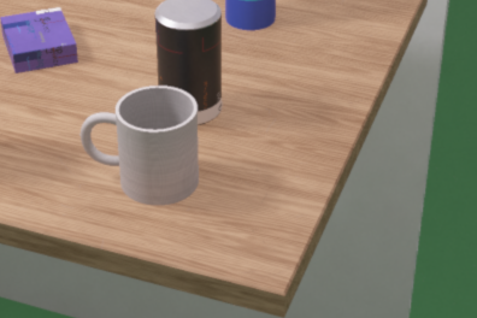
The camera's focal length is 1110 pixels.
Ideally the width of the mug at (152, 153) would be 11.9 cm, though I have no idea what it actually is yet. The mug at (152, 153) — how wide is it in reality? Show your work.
Depth: about 103.5 cm
Opposite edges: (83, 147), (197, 144)
Apparent span = sqrt((197 - 83)^2 + (147 - 144)^2) = 114 px
Physical span = depth * apparent span / focal length = 103.5 * 114 / 1110 = 10.6 cm
